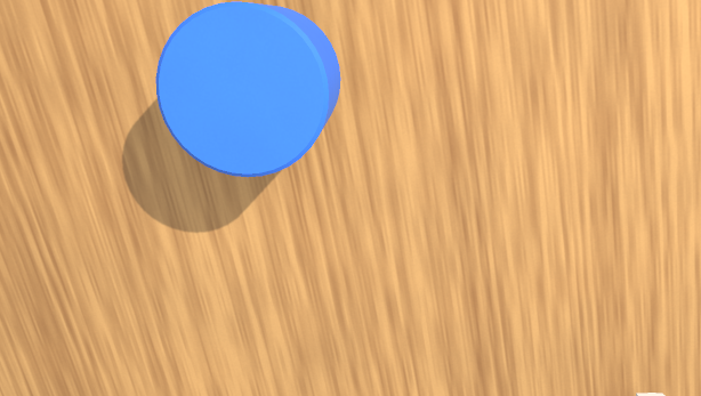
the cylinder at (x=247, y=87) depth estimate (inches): 6.2
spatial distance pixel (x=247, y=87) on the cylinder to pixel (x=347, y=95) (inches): 2
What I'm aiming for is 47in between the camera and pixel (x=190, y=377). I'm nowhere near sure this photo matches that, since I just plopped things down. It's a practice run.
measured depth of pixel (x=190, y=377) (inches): 9.2
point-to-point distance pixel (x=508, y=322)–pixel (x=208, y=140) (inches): 5.1
